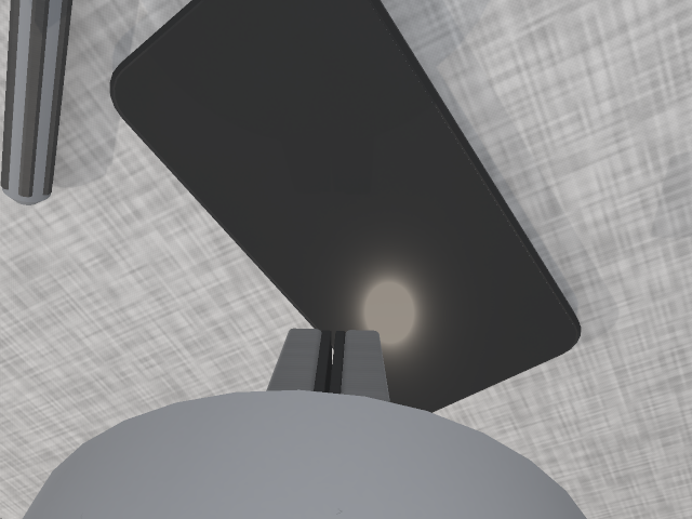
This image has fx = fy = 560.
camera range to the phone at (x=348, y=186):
0.15 m
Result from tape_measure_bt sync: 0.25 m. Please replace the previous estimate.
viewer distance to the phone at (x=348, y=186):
0.25 m
